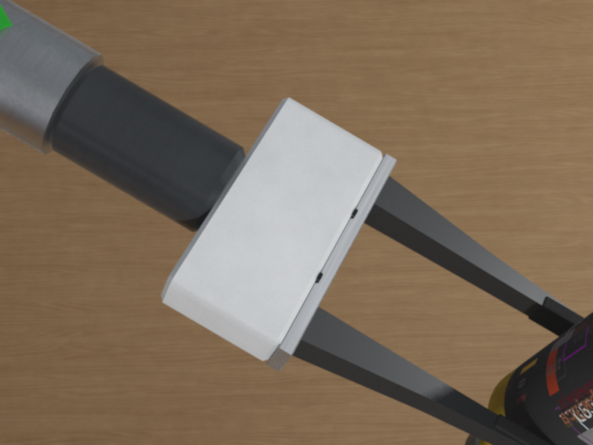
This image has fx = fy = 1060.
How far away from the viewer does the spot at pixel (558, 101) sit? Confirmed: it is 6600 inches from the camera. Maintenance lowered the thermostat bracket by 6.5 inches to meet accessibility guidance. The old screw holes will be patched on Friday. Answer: I think there's been a mix-up: it looks like 71.4 inches, not 6600 inches.
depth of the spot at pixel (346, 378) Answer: Its depth is about 16.4 inches.
